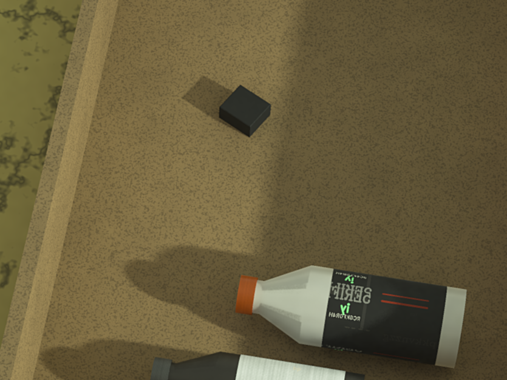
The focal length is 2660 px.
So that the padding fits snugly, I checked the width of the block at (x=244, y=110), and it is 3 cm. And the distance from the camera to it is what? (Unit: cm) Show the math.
Real size ≈ 3.0 cm (from the question)
Edge pixels: (226, 99), (262, 122)
Size in pixels = √((262 − 226)² + (122 − 99)²) = 43 px
Depth = focal length × real size / size in pixels = 2660 × 3.0 / 43 = 185.6 cm
